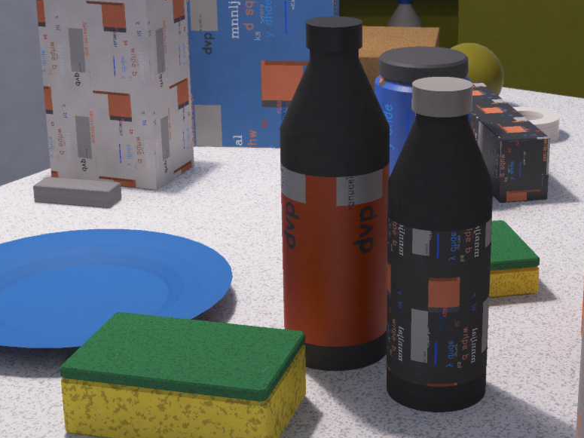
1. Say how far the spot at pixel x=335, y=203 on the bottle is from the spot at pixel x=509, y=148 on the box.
approx. 31.4 cm
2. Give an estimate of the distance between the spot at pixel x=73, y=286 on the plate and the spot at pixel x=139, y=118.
approx. 21.1 cm
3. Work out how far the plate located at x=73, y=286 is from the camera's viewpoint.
approx. 80.9 cm
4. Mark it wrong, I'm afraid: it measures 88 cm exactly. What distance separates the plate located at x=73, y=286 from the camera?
88 cm
